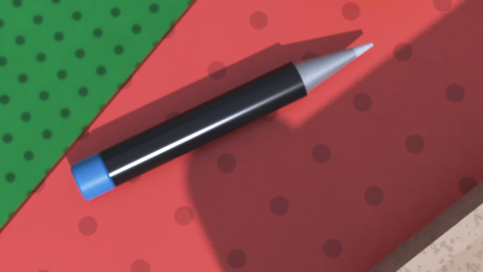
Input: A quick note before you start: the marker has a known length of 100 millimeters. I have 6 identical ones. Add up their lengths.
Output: 600 millimeters
